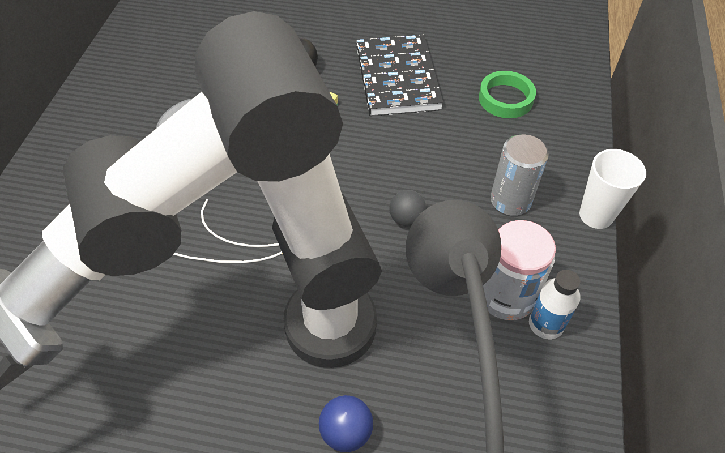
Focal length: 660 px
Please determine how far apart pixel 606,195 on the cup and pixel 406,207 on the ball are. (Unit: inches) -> 11.4 inches
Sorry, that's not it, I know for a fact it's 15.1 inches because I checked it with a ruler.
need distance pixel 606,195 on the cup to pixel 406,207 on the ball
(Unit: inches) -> 15.1 inches
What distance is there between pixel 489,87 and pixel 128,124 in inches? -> 33.9 inches
